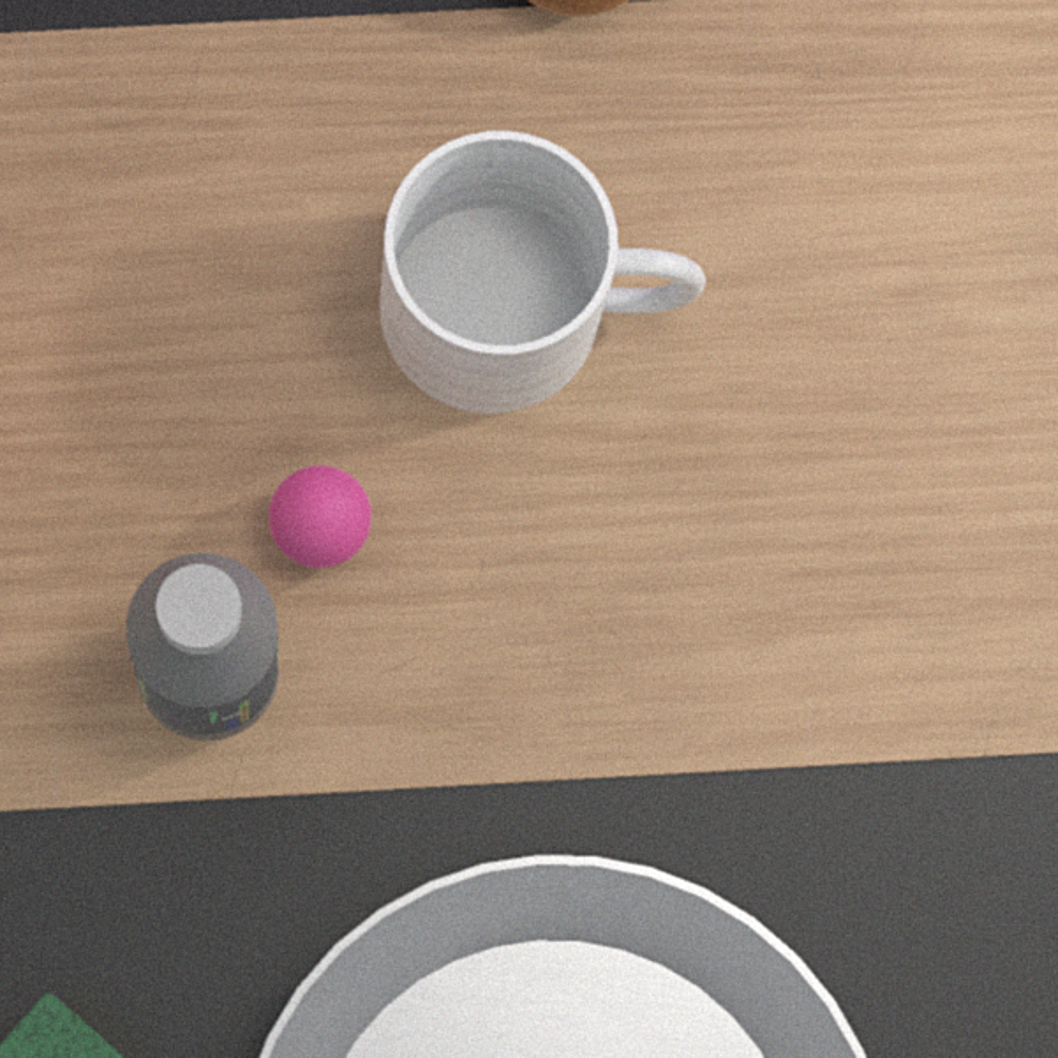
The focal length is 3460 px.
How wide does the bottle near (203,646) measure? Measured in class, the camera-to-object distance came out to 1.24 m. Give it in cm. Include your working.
Distance from the camera = 124.0 cm (given)
Opposite edges: (129, 647), (277, 647)
Span in pixels = 277 - 129 = 148 px
Actual span = distance from the camera · span in pixels / focal length = 124.0 · 148 / 3460 = 5.3 cm
